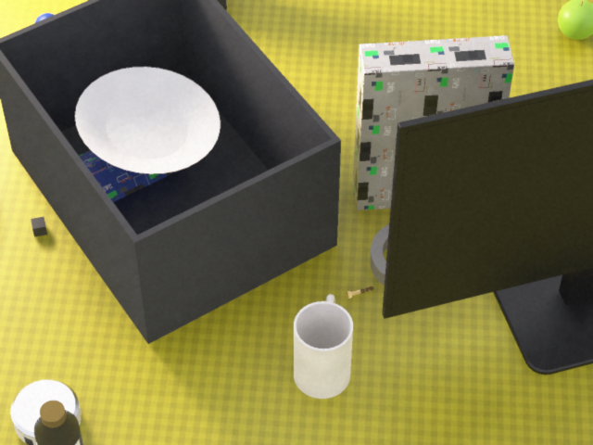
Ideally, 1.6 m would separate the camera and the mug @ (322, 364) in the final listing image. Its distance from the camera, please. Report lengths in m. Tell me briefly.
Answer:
Close to 1.88 m.
